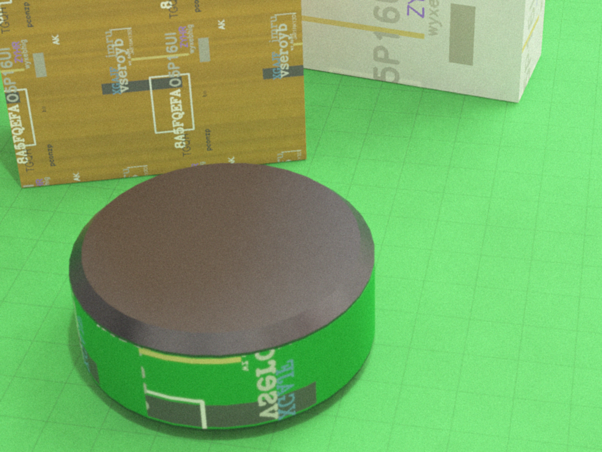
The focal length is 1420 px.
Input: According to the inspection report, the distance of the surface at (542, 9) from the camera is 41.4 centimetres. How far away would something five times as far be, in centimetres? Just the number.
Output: 207
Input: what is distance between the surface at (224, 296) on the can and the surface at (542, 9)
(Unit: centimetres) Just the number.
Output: 16.5
